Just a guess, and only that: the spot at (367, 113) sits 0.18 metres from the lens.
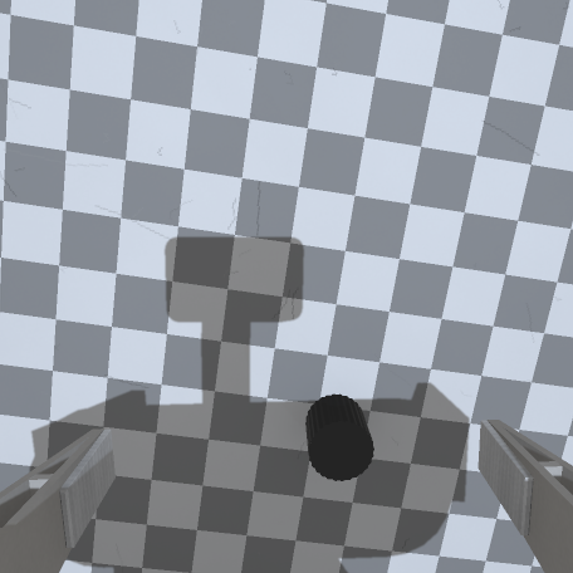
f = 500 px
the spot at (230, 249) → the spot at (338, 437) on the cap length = 0.066 metres
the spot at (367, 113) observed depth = 0.148 metres
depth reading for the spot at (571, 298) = 0.161 metres
